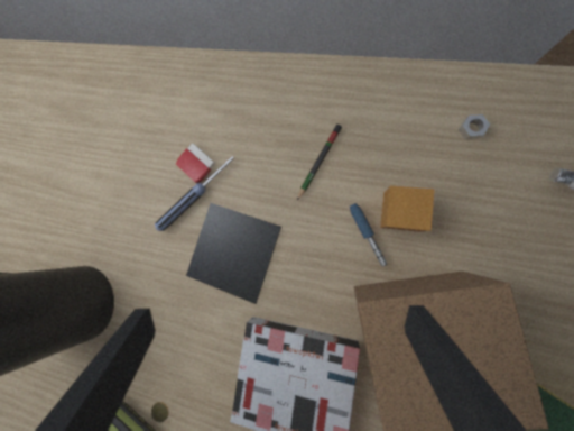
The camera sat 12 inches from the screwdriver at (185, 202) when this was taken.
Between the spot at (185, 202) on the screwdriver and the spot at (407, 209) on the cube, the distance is 9 inches.
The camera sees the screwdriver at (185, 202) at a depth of 12 inches.
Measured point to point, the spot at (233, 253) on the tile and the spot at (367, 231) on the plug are 6 inches apart.
